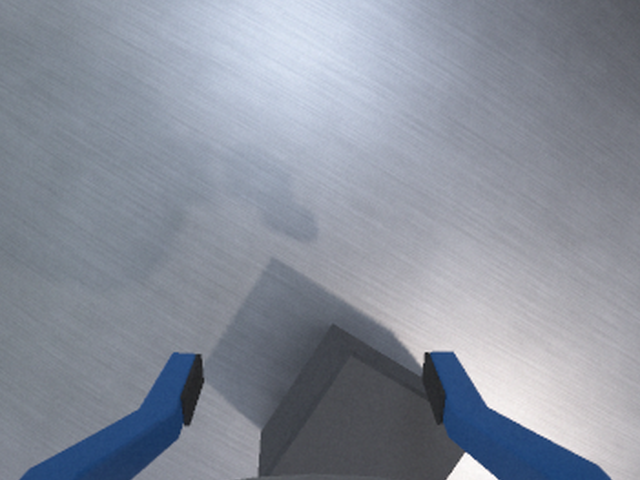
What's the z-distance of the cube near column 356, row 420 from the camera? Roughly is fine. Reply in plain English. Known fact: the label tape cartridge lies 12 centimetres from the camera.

The cube near column 356, row 420 sits about 18 centimetres away.

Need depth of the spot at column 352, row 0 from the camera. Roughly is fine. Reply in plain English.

The spot at column 352, row 0 sits about 23 centimetres away.

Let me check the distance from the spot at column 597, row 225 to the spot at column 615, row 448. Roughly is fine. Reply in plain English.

Estimated: 11 centimetres.

